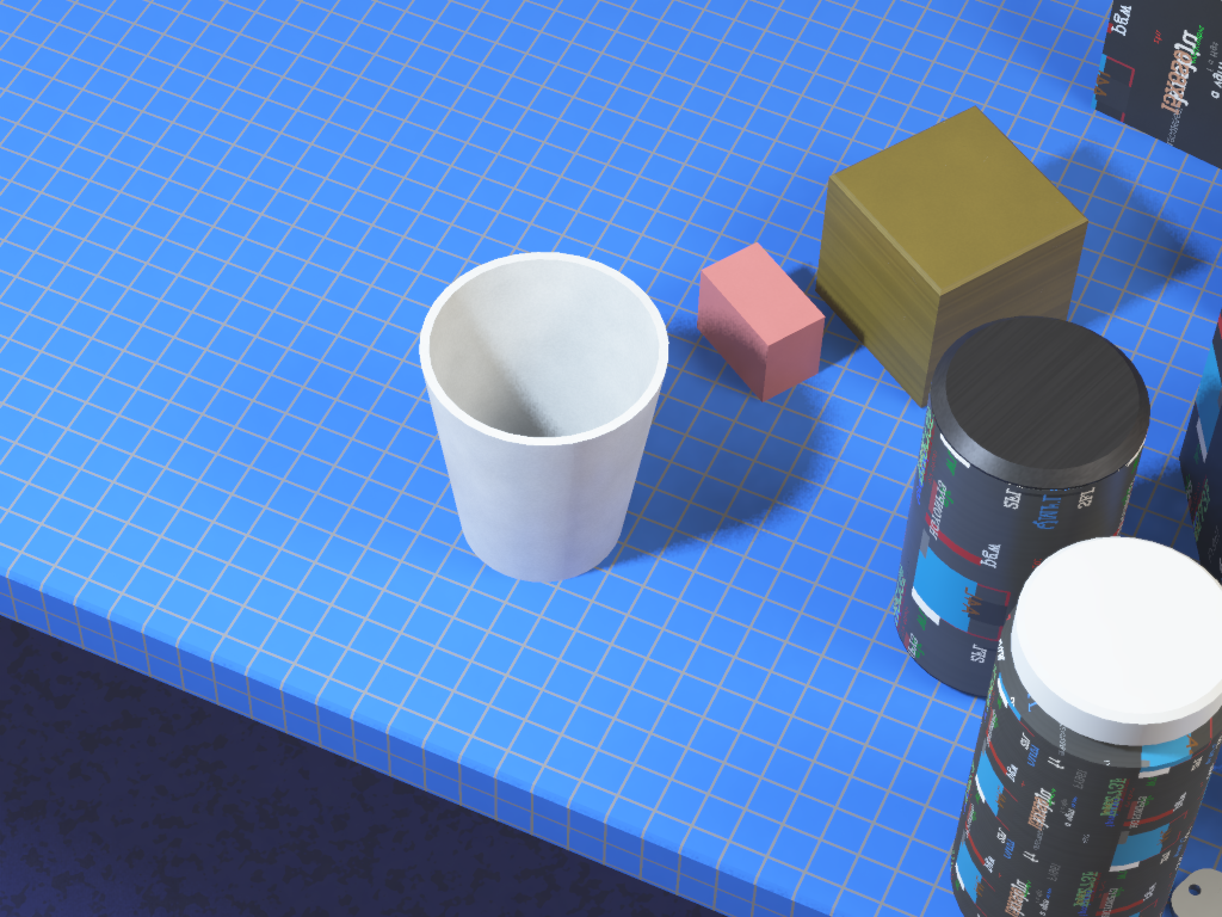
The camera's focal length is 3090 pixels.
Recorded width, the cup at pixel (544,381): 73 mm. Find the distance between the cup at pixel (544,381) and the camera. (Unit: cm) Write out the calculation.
True size ~ 7.3 cm (from the question)
Endpoints: (440, 441), (660, 386)
Apparent size = sqrt((660 - 440)**2 + (441 - 386)**2) = 227 px
Distance from the camera = focal length * true size / apparent size = 3090 * 7.3 / 227 = 99.4 cm
